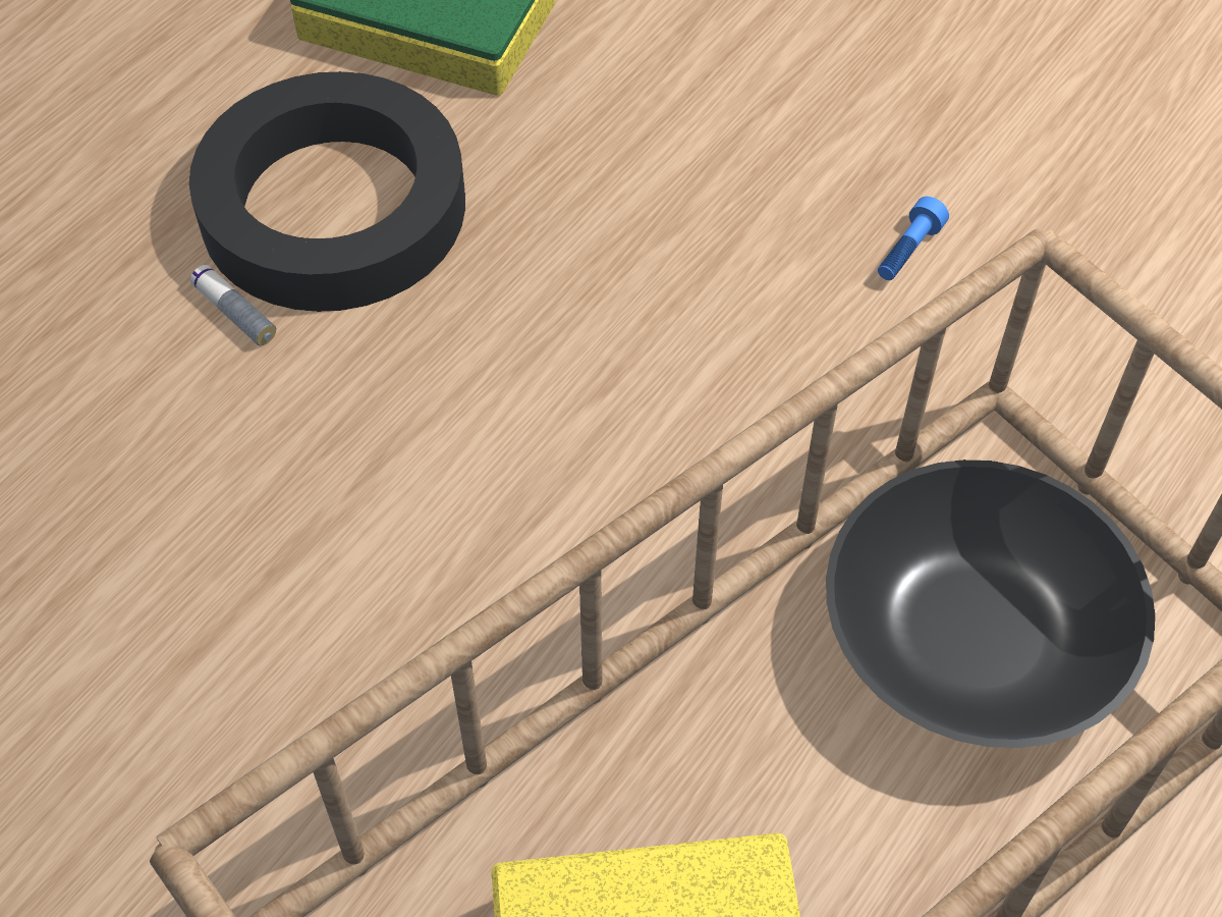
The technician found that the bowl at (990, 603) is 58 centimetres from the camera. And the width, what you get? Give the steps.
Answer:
Depth = 58.0 cm (your figure)
Edge pixels: (831, 551), (1149, 657)
Size in pixels = sqrt((1149 - 831)^2 + (657 - 551)^2) = 335 px
Focal length ≈ 1760 px
Actual size = depth * size in pixels / focal length = 58.0 * 335 / 1760 = 11.0 cm
